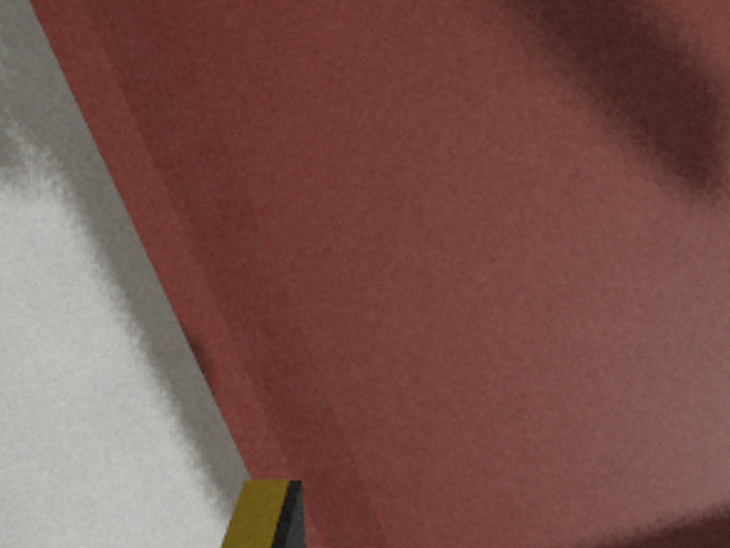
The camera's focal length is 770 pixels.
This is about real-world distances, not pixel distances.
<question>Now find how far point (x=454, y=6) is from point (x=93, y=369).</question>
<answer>approx 9.3cm</answer>
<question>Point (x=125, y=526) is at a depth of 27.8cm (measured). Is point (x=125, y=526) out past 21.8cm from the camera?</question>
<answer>yes</answer>
